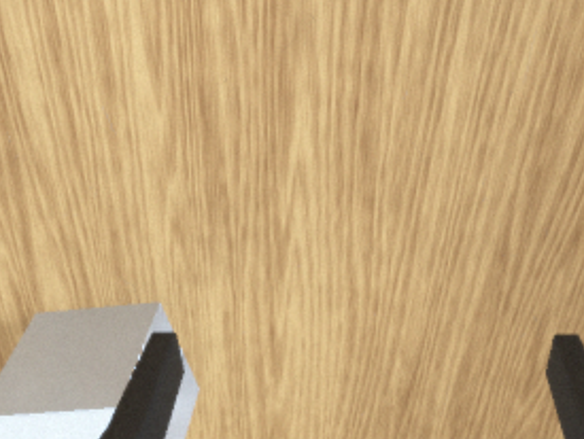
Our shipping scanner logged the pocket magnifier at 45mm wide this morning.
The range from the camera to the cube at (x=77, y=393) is 273mm.
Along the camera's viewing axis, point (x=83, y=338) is 298mm out.
